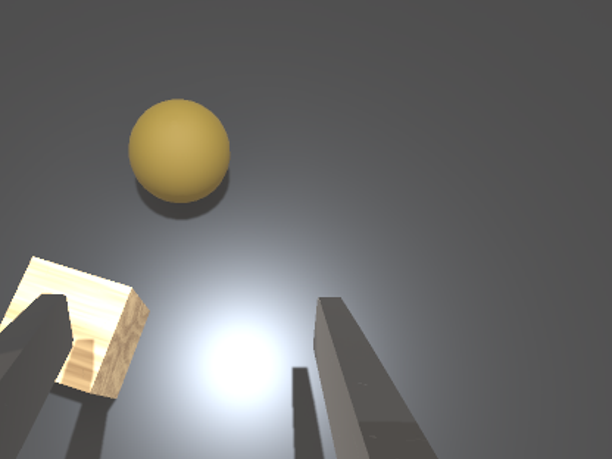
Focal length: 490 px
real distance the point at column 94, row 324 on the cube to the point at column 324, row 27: 194 millimetres
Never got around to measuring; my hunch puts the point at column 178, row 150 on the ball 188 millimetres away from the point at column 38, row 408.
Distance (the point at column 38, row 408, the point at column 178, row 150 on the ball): 110 millimetres
